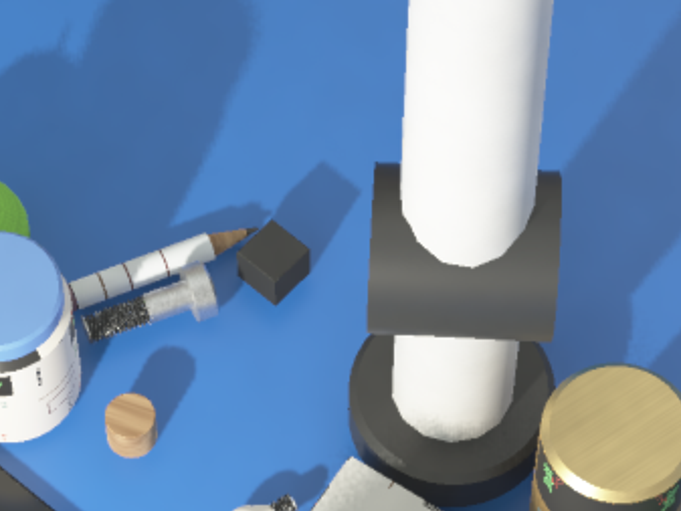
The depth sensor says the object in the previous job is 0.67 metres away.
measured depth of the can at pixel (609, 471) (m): 1.53
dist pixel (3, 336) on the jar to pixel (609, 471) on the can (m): 0.3
